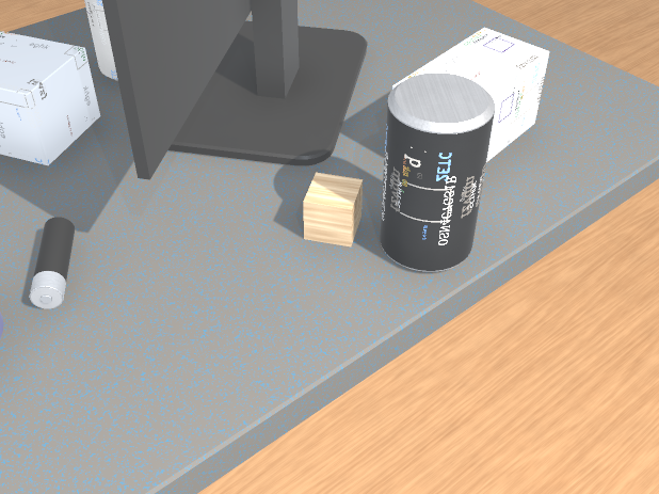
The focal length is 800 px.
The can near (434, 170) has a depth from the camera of 0.488 metres.
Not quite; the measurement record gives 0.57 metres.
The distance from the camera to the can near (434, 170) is 0.57 metres.
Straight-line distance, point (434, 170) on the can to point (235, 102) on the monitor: 0.308 metres.
